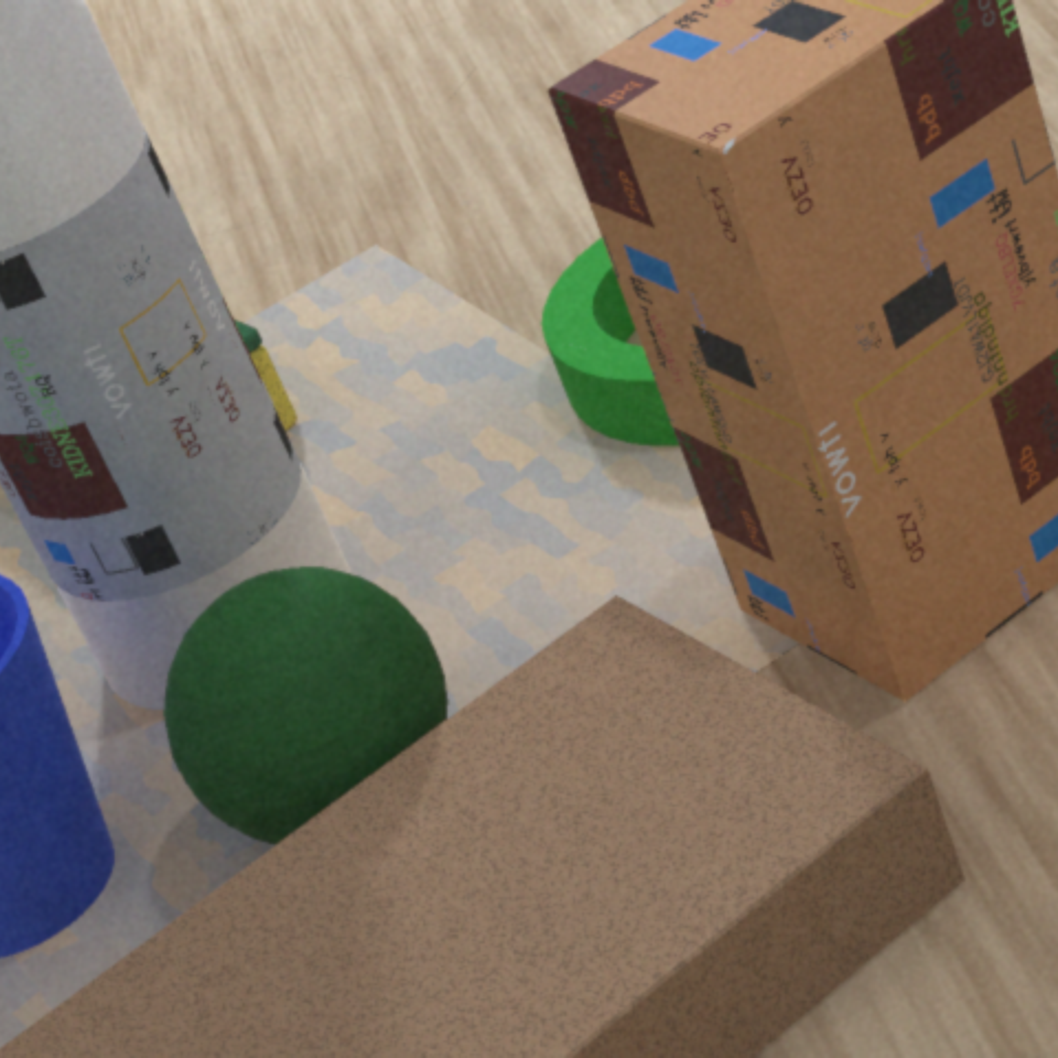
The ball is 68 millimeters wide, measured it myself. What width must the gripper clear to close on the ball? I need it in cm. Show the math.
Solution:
Real size = 6.8 cm, as given
No estimate is needed, so the answer is 6.8 cm.
